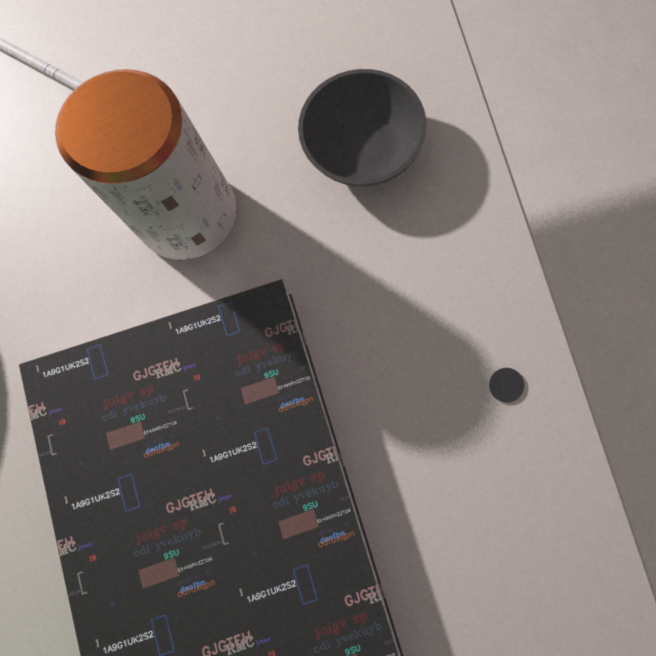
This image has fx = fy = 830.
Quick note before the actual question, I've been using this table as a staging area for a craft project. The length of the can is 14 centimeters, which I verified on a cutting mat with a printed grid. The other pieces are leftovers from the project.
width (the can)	7.1 centimeters
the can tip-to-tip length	14 centimeters
